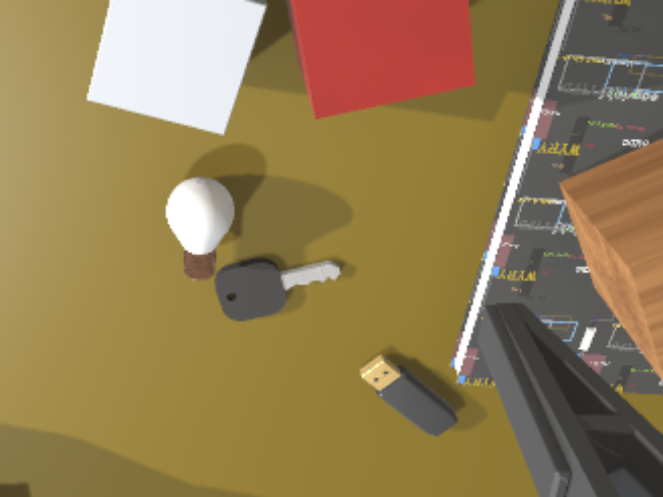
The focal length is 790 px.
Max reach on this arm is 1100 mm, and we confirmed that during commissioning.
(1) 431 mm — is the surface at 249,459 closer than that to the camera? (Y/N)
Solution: Y
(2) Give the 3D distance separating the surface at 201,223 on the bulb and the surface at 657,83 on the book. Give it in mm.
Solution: 162
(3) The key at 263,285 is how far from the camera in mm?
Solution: 309
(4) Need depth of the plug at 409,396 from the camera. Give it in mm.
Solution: 347
